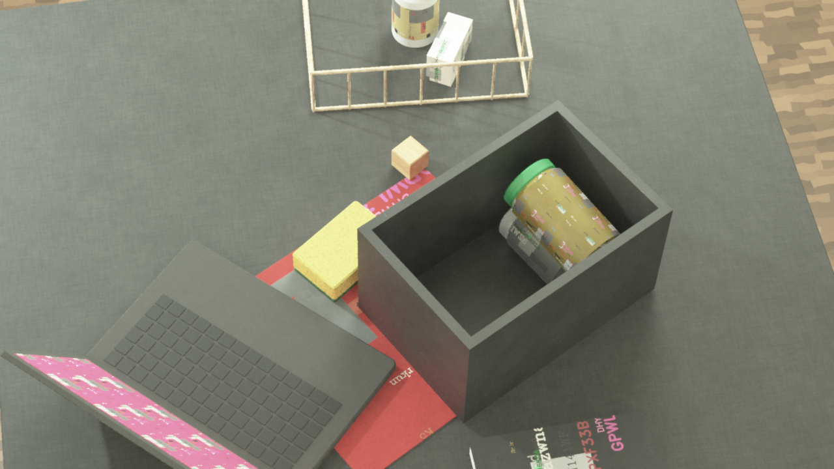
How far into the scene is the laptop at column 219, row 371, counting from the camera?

About 2.12 m.

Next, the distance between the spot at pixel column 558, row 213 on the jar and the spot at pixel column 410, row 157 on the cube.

About 0.26 m.

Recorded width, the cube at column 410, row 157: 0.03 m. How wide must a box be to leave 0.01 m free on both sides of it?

0.05 m.

